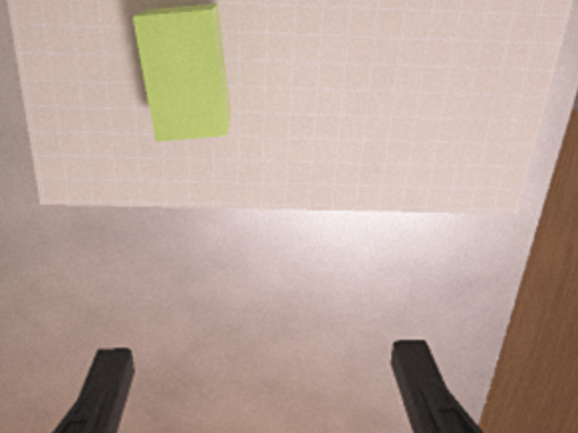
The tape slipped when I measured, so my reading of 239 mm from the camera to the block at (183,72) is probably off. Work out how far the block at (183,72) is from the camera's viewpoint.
297 mm.
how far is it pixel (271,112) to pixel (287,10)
71 mm.
